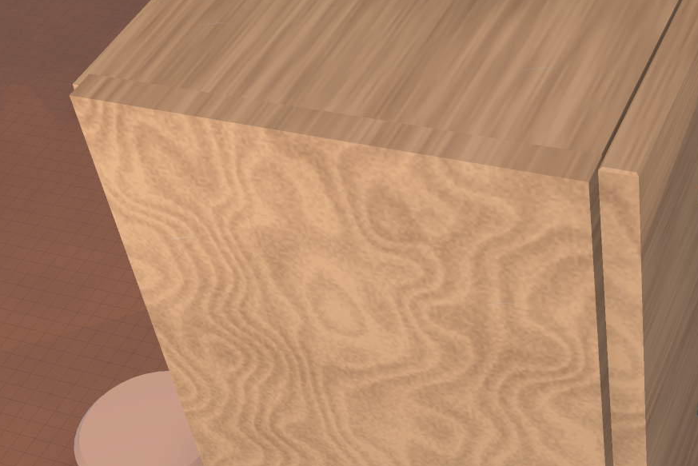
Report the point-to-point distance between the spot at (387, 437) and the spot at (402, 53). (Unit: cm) 17.5cm.
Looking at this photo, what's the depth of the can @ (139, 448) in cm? 74.2cm.
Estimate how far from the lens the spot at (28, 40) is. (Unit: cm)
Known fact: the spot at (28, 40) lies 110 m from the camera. I think there's been a mix-up: it looks like 113cm, not 110 m.
